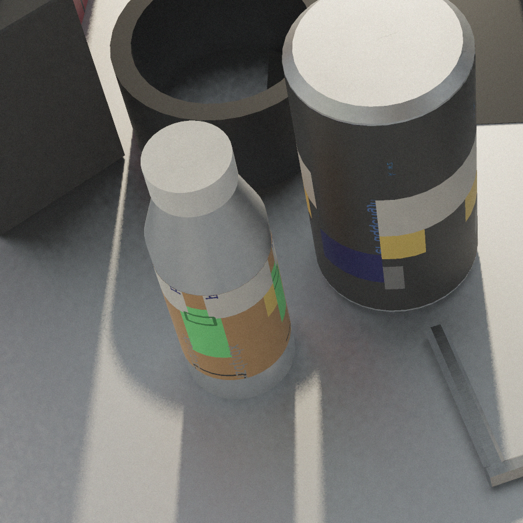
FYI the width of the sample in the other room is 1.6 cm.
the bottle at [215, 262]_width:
4.2 cm
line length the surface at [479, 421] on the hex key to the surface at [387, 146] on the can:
11.5 cm
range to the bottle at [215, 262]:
47.1 cm
